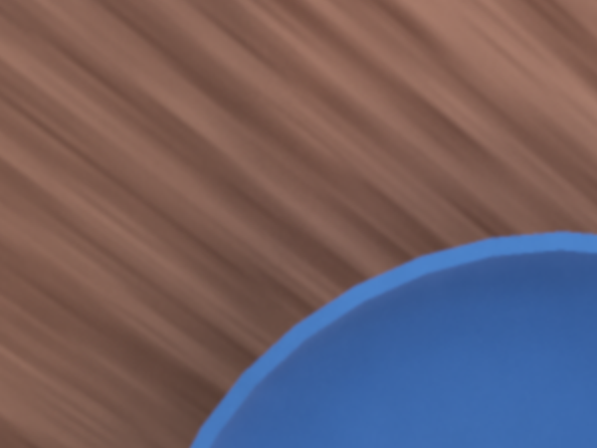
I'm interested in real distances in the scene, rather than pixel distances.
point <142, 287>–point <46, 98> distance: 4 centimeters
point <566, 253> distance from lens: 18.8 centimeters
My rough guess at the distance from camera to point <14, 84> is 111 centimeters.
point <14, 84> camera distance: 19.6 centimeters
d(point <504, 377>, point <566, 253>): 4.2 centimeters
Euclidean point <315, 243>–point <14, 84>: 6.4 centimeters
